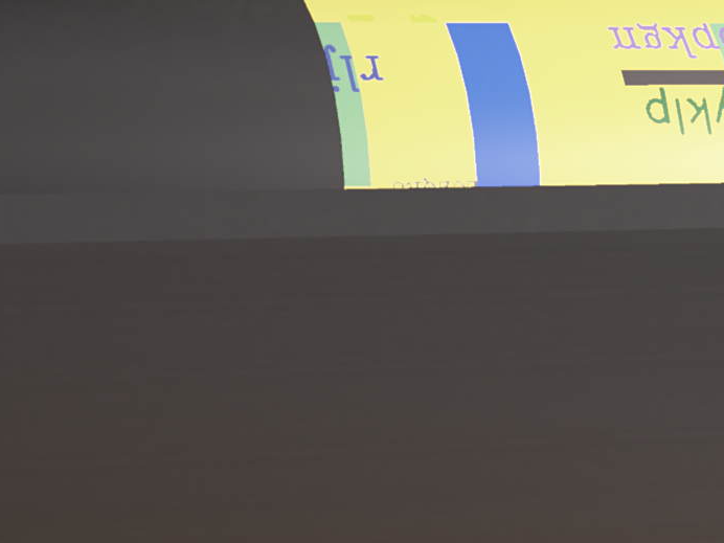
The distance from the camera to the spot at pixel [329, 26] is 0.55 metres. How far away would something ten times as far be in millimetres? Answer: That would be 5500 millimetres.
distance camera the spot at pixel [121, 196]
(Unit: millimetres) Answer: Depth: 482 millimetres.
